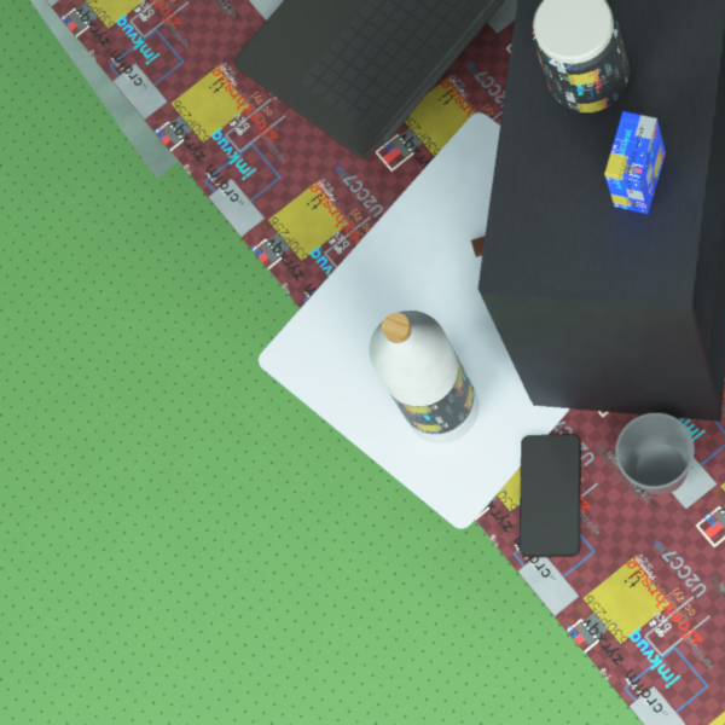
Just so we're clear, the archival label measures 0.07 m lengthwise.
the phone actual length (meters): 0.14
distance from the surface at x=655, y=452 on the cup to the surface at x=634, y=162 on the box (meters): 0.53
